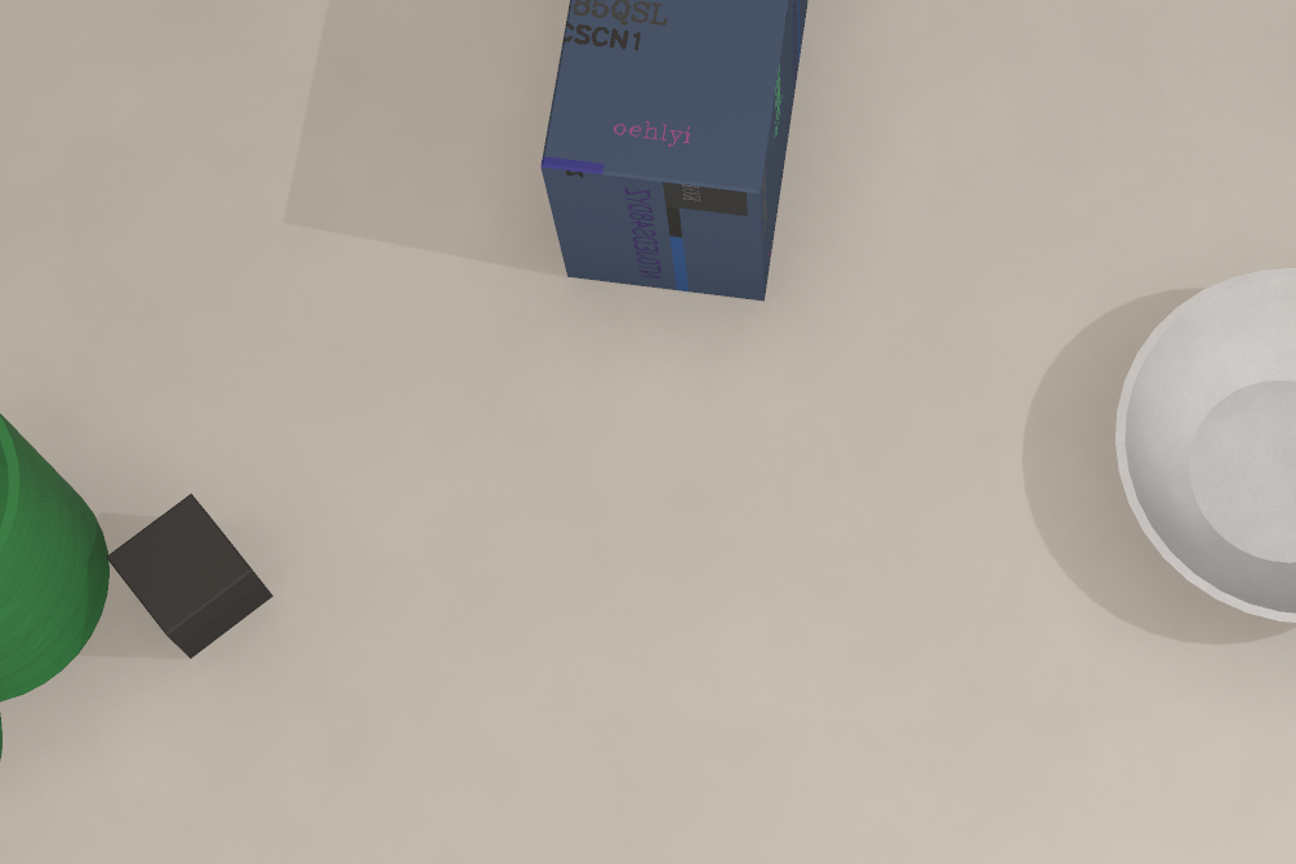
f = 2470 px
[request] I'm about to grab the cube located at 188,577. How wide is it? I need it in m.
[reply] roughly 0.031 metres
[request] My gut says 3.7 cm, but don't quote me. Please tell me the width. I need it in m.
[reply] roughly 0.031 metres
